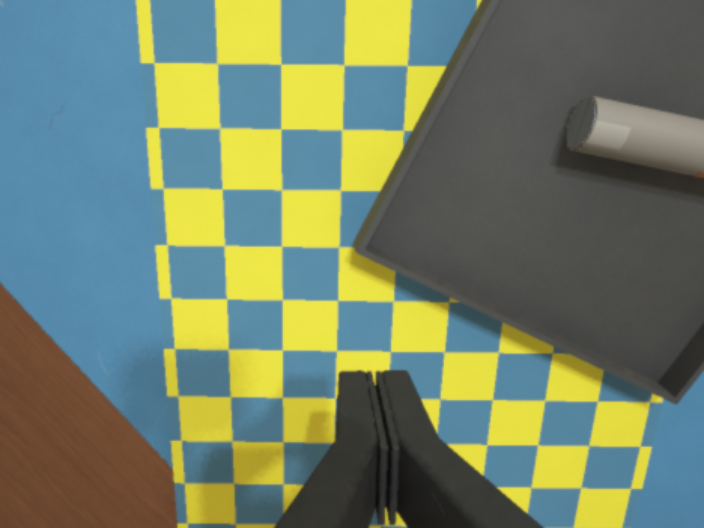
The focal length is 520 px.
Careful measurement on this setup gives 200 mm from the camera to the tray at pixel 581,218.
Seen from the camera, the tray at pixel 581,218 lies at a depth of 200 mm.
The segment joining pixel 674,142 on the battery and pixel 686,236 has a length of 47 mm.
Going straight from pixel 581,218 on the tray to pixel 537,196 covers 19 mm.
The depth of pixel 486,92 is 183 mm.
